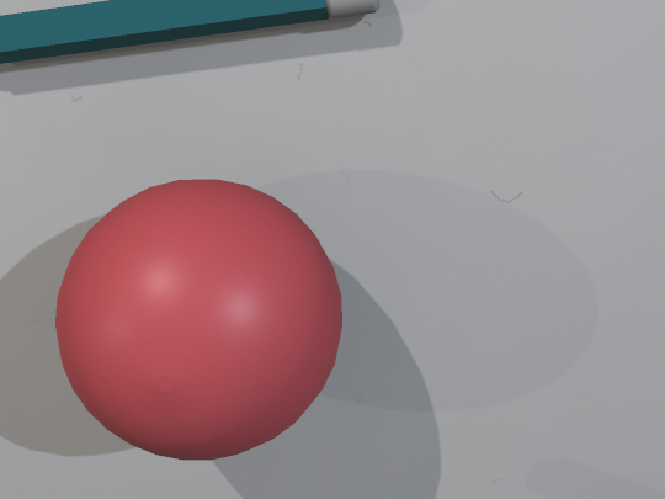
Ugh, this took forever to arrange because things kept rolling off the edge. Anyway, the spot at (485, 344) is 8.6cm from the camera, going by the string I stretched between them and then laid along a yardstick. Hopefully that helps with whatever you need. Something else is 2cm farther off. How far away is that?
10.6cm
